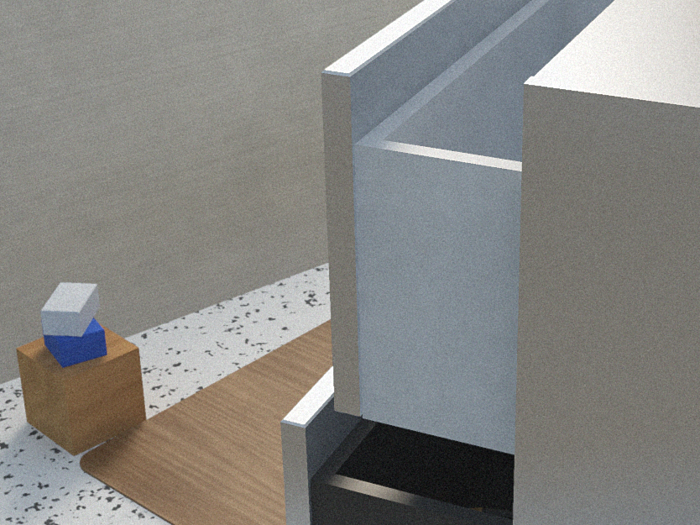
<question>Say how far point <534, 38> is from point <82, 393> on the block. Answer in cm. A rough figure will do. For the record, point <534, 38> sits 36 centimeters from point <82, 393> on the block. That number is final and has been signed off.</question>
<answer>36 centimeters</answer>
